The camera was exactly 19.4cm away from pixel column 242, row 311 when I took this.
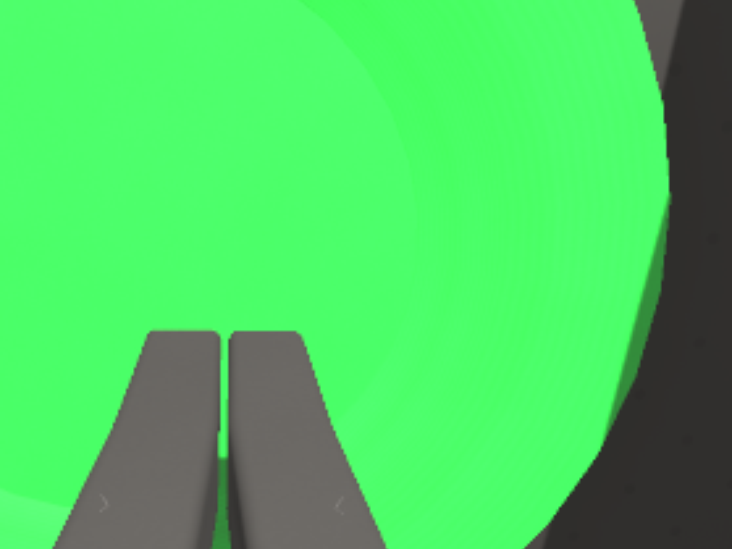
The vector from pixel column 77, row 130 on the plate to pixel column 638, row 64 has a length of 9.3cm.
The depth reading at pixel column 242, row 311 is 19.4cm.
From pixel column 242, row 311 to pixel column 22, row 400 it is 4.4cm.
